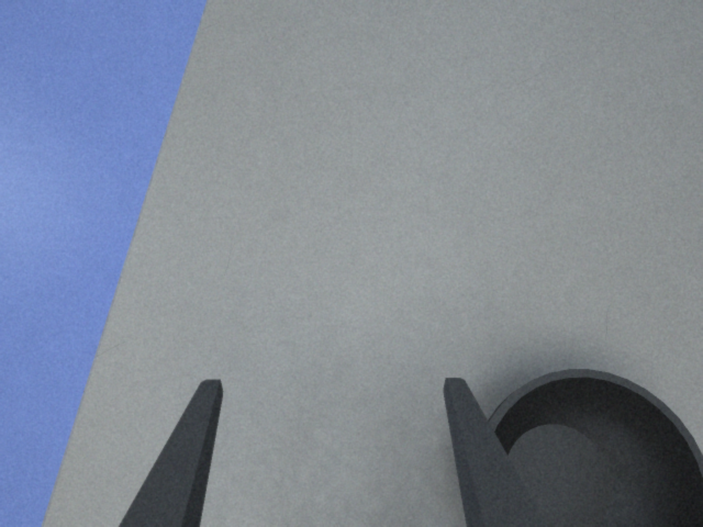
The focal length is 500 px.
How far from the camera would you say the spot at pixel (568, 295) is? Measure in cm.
22.9
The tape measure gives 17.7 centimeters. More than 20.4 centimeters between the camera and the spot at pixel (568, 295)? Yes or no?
no
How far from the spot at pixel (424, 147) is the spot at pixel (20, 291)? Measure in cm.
95.7
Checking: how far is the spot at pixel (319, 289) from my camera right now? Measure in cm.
17.6
